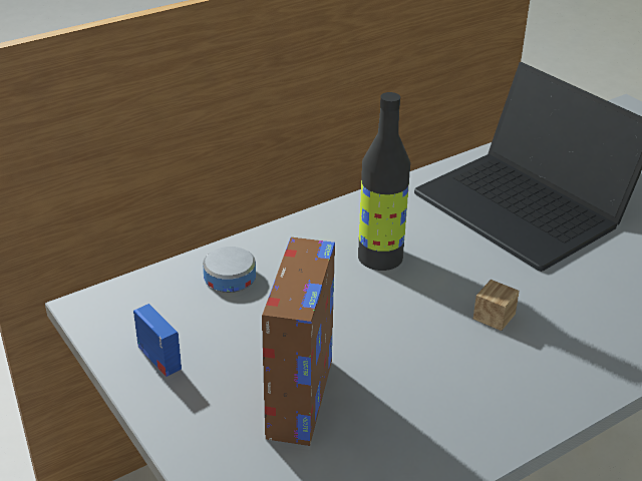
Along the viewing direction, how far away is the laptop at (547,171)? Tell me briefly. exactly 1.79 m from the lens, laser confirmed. 1.79 m, as you mentioned.
